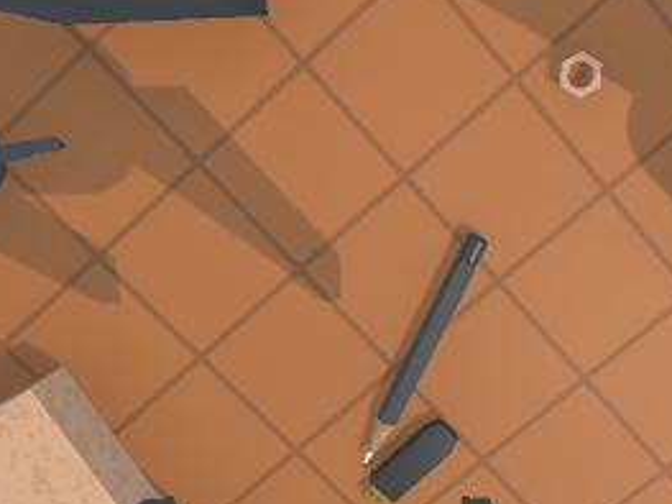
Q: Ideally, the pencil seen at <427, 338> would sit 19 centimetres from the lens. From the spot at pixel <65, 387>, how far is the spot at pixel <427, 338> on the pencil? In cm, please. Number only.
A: 12.9
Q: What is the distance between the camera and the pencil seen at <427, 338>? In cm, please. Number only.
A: 22.3
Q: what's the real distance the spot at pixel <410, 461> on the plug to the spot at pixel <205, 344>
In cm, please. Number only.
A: 8.5
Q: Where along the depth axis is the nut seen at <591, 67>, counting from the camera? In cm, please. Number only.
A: 19.6
